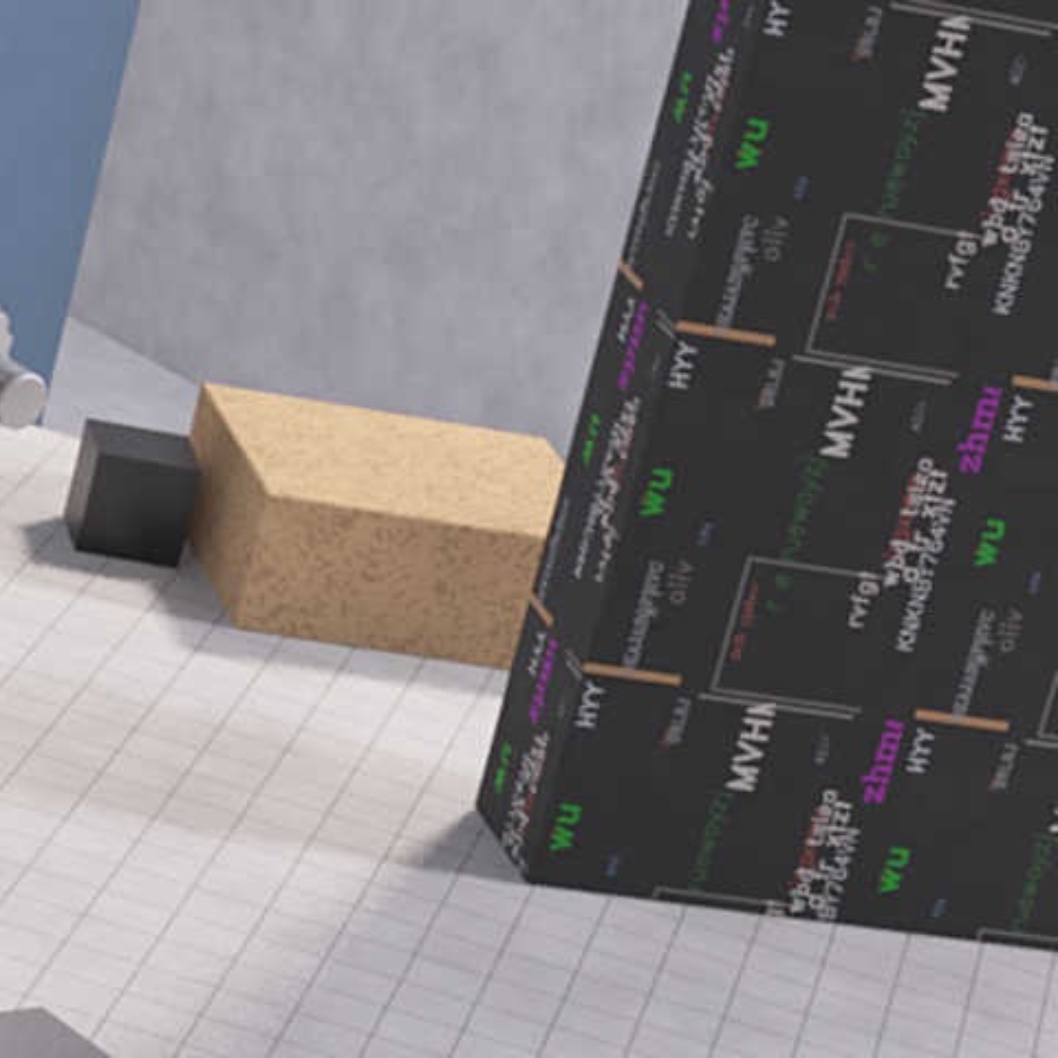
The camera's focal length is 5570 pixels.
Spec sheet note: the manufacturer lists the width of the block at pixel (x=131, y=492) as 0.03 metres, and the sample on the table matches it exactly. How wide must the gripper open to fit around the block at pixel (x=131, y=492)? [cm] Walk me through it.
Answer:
Real span ≈ 3.0 cm (your figure)
There's nothing to calculate: the width is 3.0 cm.
